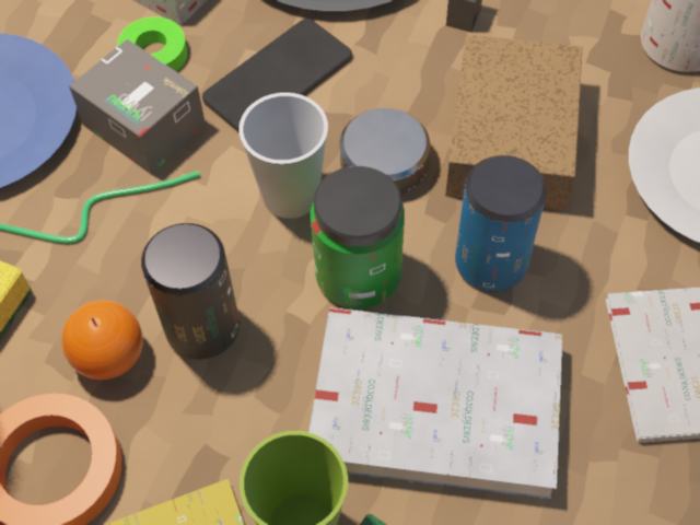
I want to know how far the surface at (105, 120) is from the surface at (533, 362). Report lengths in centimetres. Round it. 45cm
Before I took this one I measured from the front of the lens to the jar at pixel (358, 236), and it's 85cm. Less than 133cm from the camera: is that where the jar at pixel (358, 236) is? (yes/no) yes
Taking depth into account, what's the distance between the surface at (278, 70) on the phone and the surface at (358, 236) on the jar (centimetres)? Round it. 30cm
